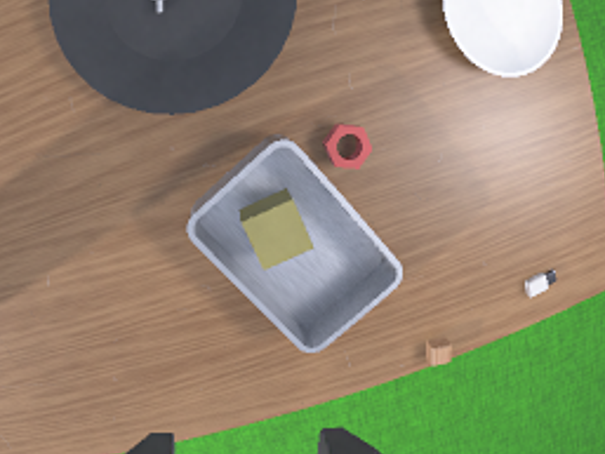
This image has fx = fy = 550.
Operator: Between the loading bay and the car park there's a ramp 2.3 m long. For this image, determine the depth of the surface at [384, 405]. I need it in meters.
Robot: About 1.223 m.
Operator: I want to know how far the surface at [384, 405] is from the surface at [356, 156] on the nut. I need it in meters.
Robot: About 0.943 m.
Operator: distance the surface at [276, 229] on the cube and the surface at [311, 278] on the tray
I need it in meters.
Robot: About 0.076 m.
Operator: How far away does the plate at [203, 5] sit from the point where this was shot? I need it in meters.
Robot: About 0.381 m.
